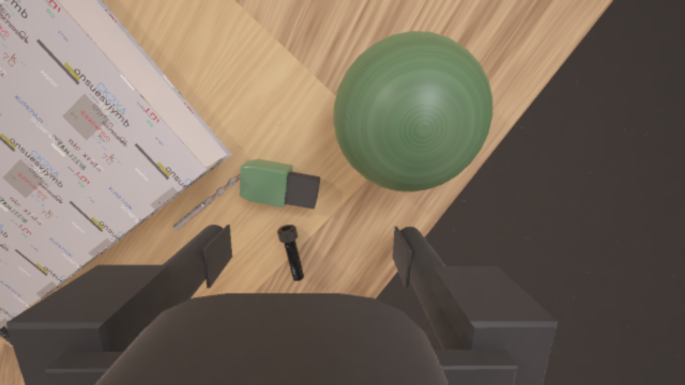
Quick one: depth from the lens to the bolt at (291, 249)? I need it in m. 0.186 m
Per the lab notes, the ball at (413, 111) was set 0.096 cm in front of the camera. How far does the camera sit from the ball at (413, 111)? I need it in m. About 0.096 m, going by the photo. Is 0.096 cm a typo?
